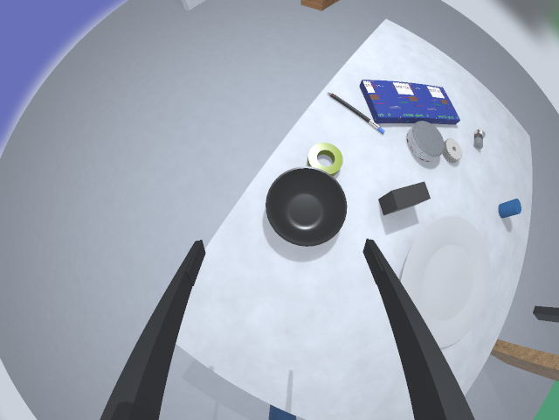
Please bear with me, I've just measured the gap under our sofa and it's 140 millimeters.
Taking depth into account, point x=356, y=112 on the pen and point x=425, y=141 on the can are 154 millimeters apart.
